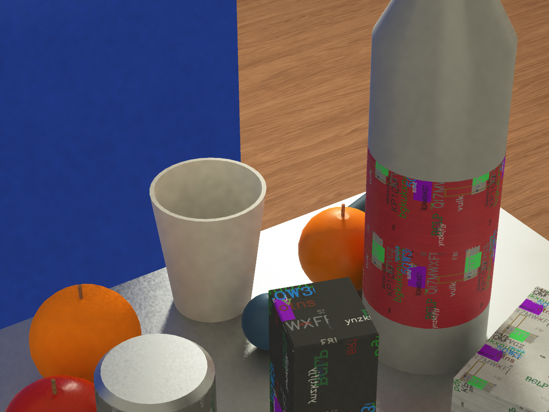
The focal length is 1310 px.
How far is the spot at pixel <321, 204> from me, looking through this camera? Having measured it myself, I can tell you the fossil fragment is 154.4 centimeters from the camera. Around 266.2 centimeters.
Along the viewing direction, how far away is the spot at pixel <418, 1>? Maybe 76.3 centimeters.
